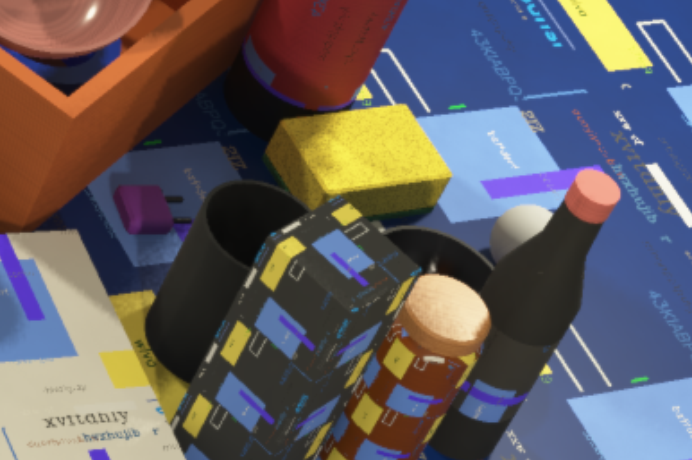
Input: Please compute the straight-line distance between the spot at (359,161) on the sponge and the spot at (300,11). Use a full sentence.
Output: The vector from the spot at (359,161) on the sponge to the spot at (300,11) has a length of 11 cm.
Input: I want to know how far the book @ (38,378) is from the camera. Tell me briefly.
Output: The book @ (38,378) sits 227 cm from the camera.
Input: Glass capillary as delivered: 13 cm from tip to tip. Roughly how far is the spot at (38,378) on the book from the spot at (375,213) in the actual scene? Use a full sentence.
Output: The 3D distance between the spot at (38,378) on the book and the spot at (375,213) comes to 34 cm.
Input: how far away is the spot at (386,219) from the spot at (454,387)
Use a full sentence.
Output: Going straight from the spot at (454,387) to the spot at (386,219) covers 28 cm.
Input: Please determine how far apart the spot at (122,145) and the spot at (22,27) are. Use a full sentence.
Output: The spot at (122,145) and the spot at (22,27) are 12 cm apart.
